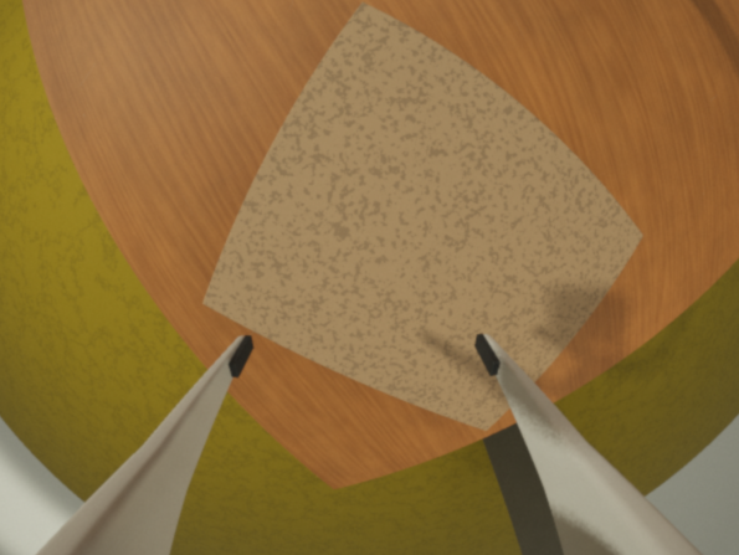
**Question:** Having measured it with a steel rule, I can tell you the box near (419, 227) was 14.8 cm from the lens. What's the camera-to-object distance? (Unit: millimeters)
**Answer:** 148 mm

